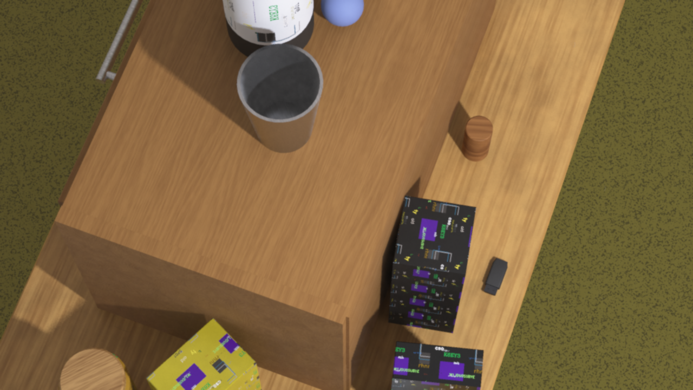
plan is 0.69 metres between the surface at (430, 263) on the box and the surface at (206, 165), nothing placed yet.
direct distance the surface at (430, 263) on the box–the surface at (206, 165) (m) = 0.25
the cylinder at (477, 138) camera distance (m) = 1.89
